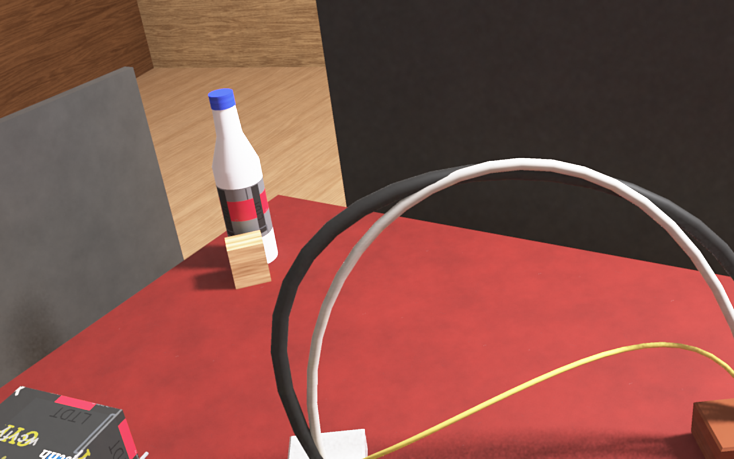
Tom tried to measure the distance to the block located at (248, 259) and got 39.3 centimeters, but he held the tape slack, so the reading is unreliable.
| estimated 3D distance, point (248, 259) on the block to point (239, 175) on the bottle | 10.4 centimeters |
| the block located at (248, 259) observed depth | 99.9 centimeters |
